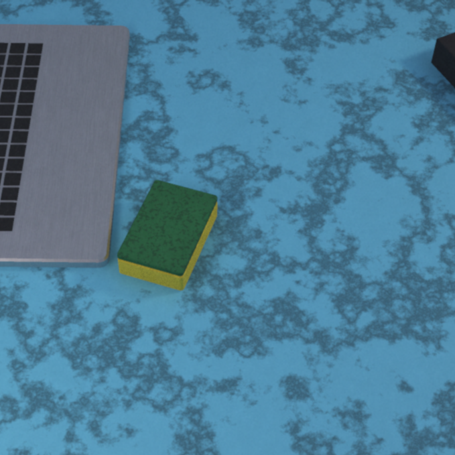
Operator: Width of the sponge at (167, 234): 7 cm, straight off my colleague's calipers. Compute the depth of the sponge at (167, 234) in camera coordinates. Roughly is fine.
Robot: around 94 cm
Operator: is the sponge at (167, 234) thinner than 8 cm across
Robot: yes
